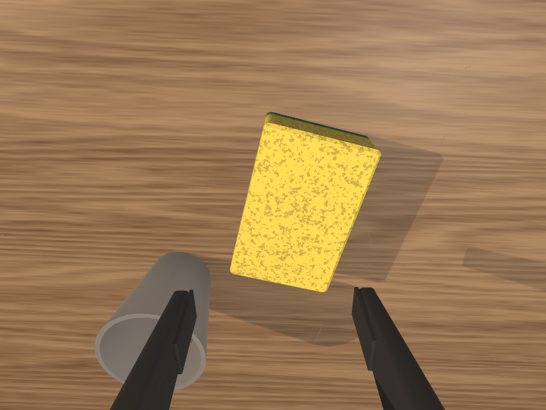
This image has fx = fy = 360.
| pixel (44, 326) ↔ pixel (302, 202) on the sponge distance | 265 mm |
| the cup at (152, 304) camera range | 214 mm |
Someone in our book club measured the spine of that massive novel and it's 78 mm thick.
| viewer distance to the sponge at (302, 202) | 223 mm |
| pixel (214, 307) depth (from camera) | 305 mm |
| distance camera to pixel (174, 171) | 251 mm |
